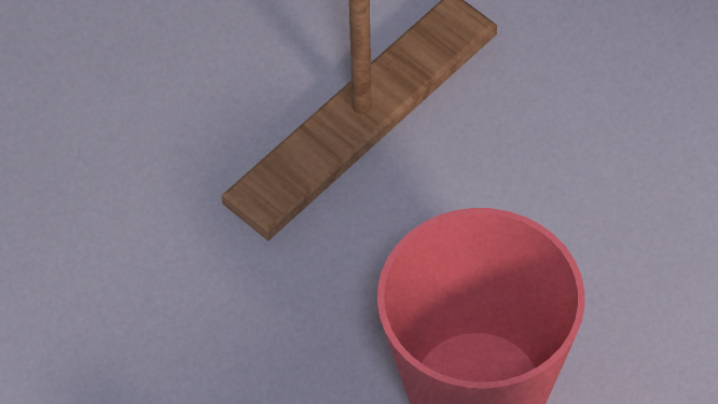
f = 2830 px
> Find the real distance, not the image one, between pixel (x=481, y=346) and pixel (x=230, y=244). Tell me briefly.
The distance is about 0.4 feet.
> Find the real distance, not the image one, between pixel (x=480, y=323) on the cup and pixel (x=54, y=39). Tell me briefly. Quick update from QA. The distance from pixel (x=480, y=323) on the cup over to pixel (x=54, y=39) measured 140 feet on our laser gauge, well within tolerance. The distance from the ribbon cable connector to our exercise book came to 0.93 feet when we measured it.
140 feet can't be right. It looks like about 0.9 feet.
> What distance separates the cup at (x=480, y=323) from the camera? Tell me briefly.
About 4.2 feet from the camera.
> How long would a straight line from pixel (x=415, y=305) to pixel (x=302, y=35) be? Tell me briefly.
Roughly 0.6 feet in a straight line.
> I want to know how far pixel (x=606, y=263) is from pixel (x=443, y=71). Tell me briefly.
That's roughly 0.4 feet.
